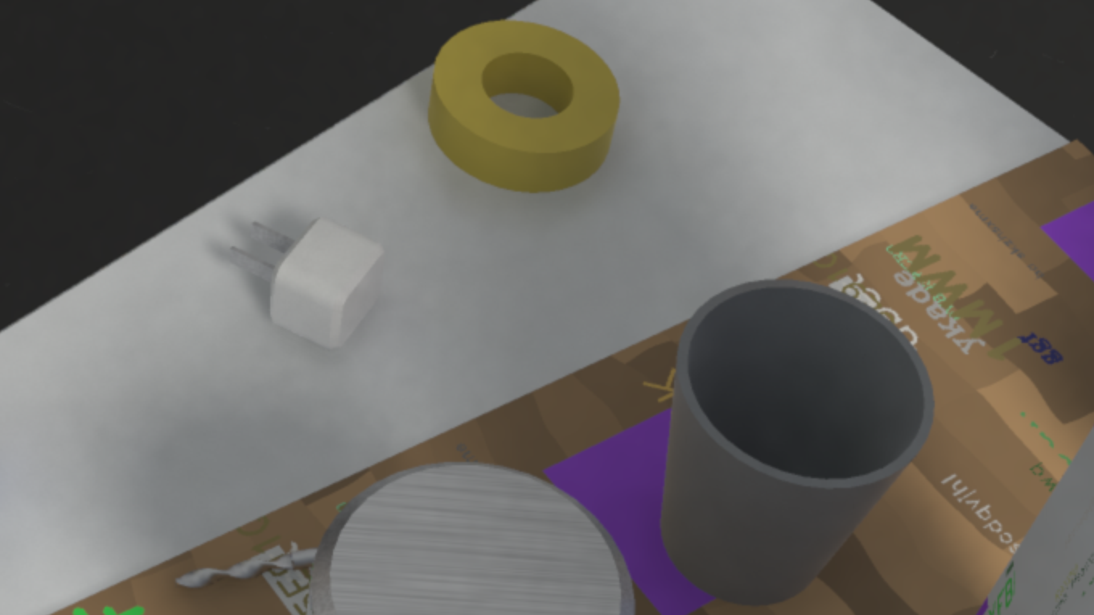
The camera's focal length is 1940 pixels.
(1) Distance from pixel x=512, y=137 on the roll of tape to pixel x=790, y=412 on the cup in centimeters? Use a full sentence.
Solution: The vector from pixel x=790, y=412 on the cup to pixel x=512, y=137 on the roll of tape has a length of 14.5 cm.
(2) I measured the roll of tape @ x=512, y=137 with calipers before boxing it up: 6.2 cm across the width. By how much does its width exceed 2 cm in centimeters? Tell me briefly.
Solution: It works out to 4.2 cm.
